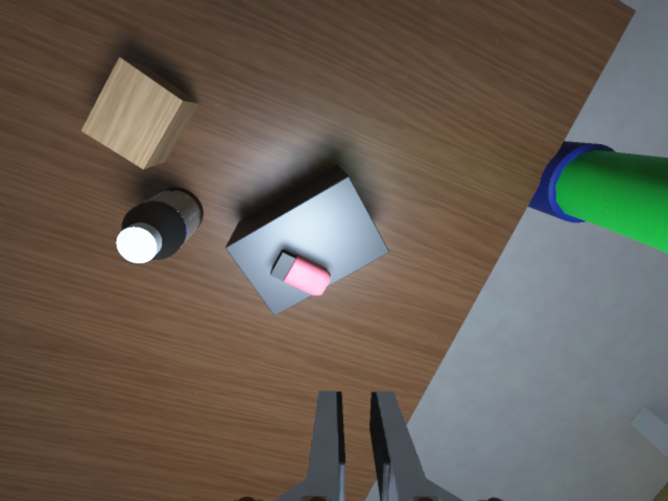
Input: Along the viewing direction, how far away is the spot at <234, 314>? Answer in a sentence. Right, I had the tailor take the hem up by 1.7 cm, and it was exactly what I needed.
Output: The depth of the spot at <234, 314> is 45.3 cm.
